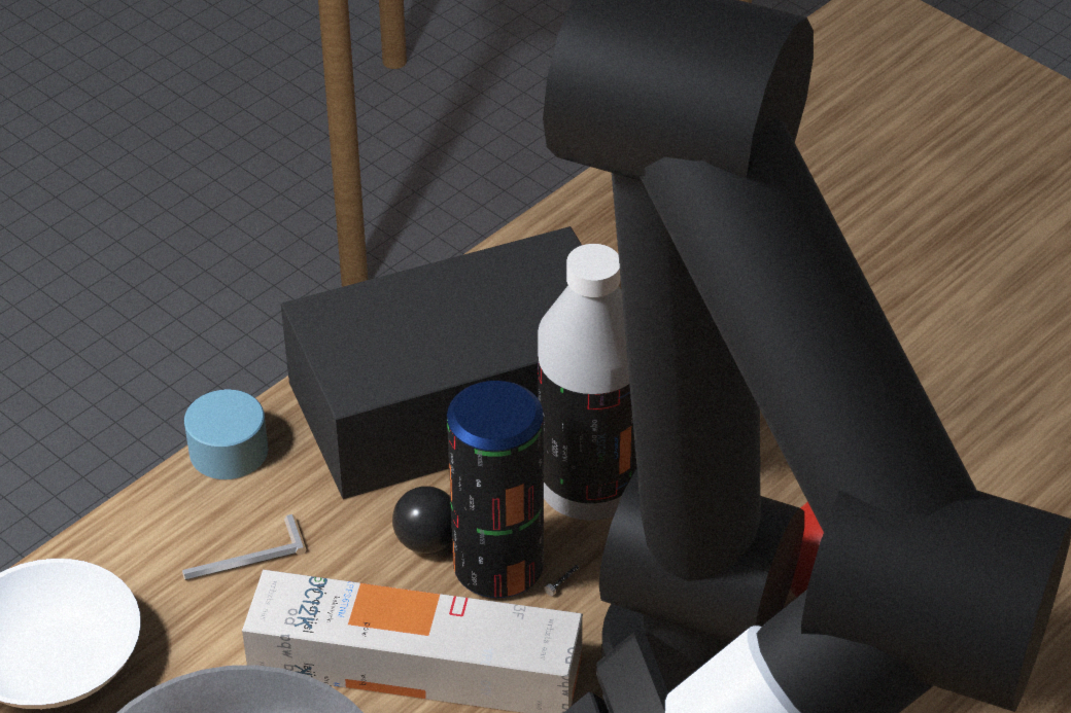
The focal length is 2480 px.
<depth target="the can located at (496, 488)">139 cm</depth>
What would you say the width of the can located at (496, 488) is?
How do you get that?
Distance from the camera ≈ 139.0 cm (from the question)
Edges: (450, 489), (543, 489)
Size in pixels = 543 - 450 = 93 px
Real size = distance from the camera × size in pixels / focal length = 139.0 × 93 / 2480 = 5.2 cm
